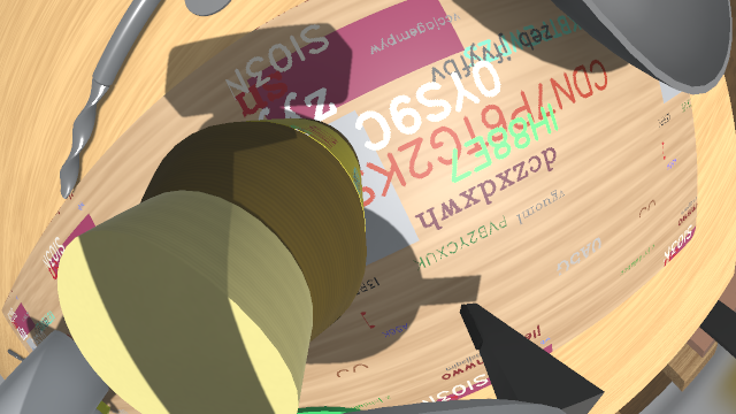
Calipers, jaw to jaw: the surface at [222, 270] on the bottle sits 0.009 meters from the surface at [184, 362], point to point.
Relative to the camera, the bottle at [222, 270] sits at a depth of 0.017 meters.
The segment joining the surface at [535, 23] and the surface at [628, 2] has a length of 0.055 meters.
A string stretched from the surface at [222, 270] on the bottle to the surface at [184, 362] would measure 0.009 meters.
